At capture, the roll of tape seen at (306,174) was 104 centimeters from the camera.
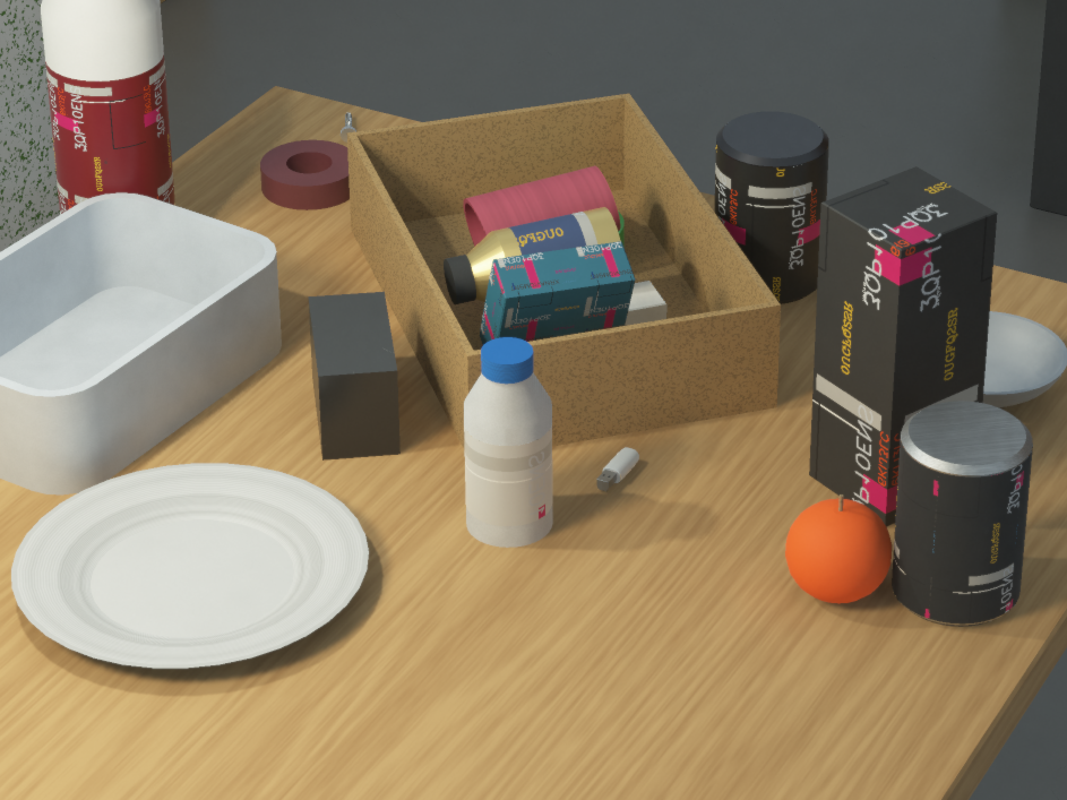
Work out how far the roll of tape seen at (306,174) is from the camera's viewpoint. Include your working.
Distance = 104.0 cm (your figure)
There's nothing to calculate: the depth is 104.0 cm.
